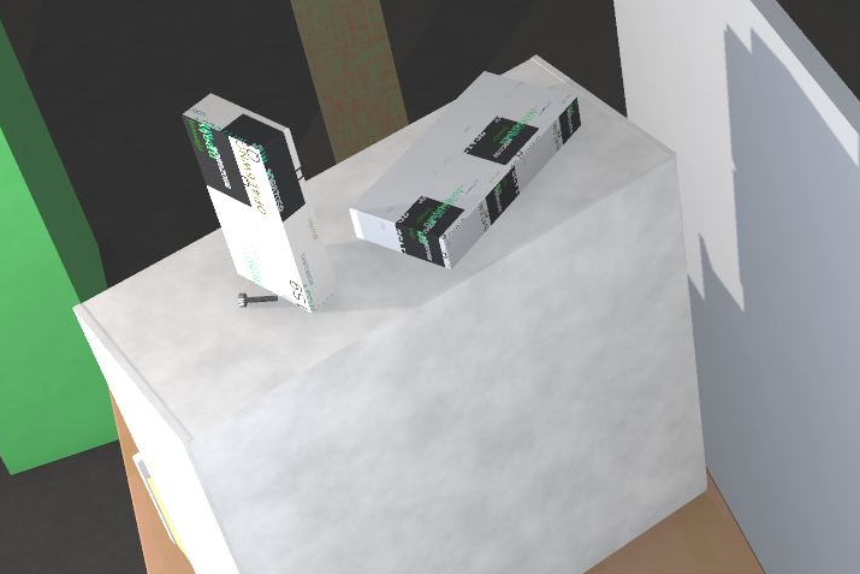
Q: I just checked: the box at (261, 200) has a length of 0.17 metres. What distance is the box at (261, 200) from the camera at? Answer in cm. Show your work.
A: Real span = 17.0 cm (as stated)
Edges: (227, 101), (301, 306)
Span in the image = √((301 - 227)² + (306 - 101)²) = 218 px
Focal length ≈ 1670 px
Depth = focal length × real span / span in the image = 1670 × 17.0 / 218 = 130.2 cm
